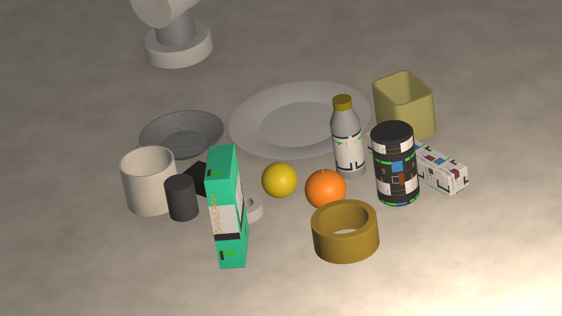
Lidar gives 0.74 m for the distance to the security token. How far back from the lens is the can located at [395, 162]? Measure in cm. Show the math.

True size ≈ 13.4 cm
Endpoints: (390, 120), (400, 206)
Size in the image = √((400 - 390)² + (206 - 120)²) = 87 px
Focal length ≈ 1970 px
Distance from the camera = focal length · true size / size in the image = 1970 · 13.4 / 87 = 303.4 cm
